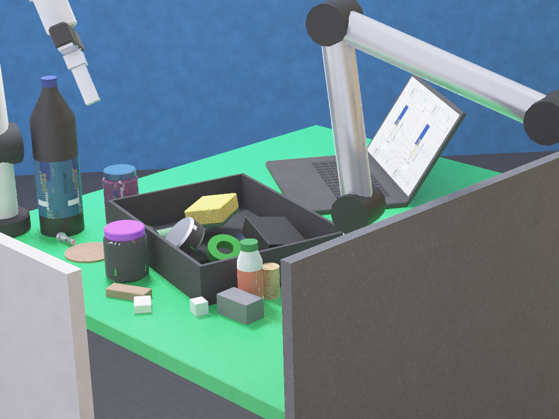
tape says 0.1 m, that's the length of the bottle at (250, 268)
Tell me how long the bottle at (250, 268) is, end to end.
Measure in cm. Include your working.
True span ≈ 10.0 cm (as stated)
Answer: 10.0 cm
